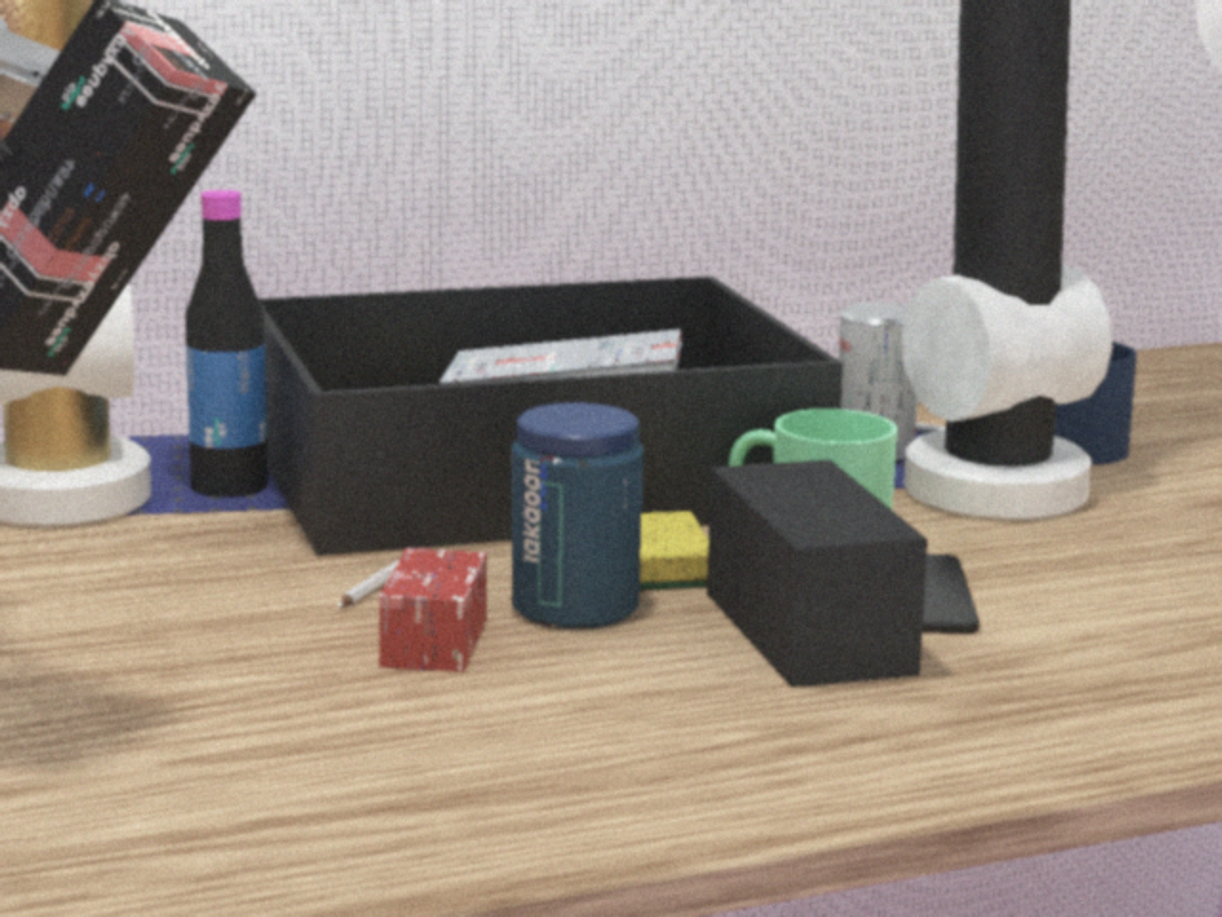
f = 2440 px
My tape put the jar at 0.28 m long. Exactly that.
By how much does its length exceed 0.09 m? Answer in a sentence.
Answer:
Going by the figure you gave, it's 0.19 m.
